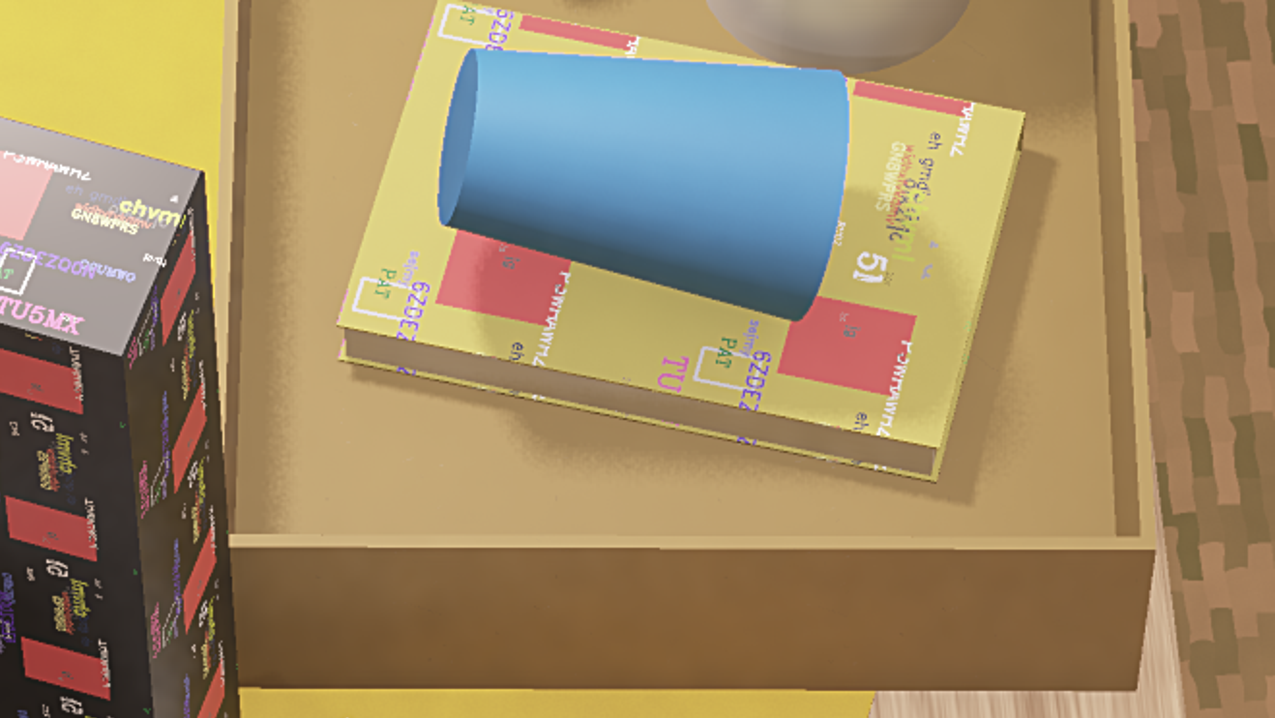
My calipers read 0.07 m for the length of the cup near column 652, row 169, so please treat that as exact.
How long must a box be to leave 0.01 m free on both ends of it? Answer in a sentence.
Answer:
Going by the figure you gave, it's 0.09 m.
